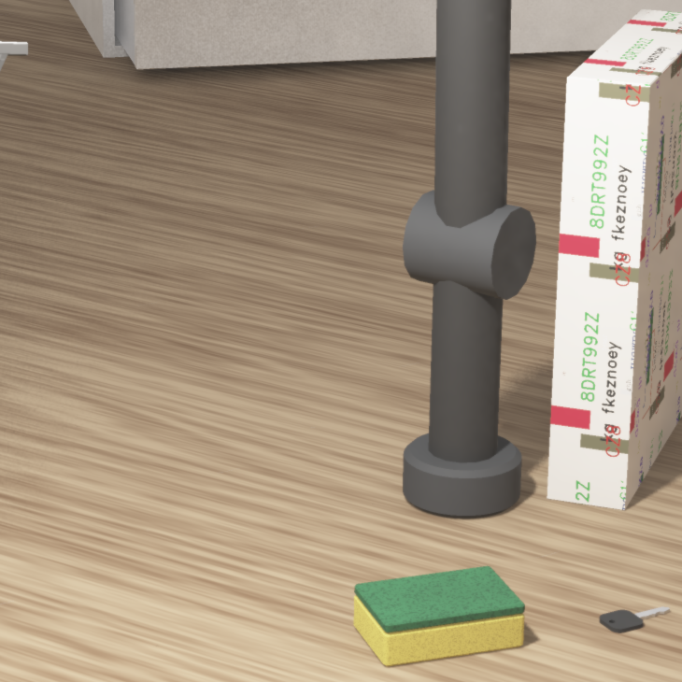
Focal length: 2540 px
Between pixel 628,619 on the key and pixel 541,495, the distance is 20 cm.
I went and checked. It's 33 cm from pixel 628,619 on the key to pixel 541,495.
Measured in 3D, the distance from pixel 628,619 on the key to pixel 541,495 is 33 cm.
